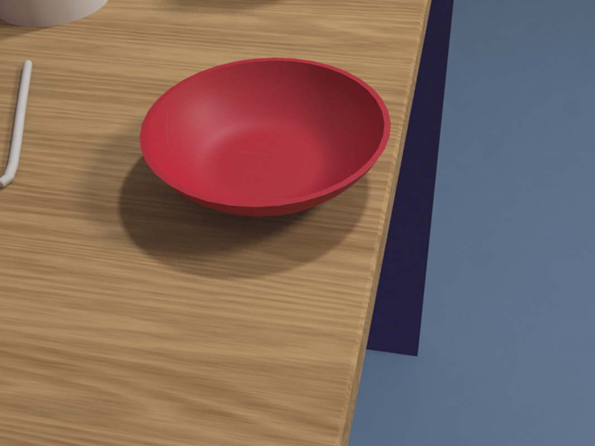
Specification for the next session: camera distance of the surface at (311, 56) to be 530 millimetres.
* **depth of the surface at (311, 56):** 463 millimetres
